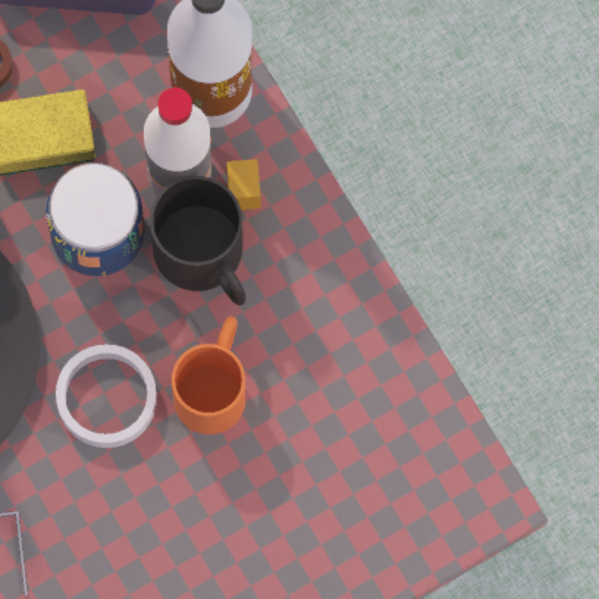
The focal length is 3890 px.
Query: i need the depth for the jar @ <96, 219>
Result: Around 11.6 ft.
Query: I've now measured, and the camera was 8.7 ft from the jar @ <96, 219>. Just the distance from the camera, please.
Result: The stated value is 8.7 ft.
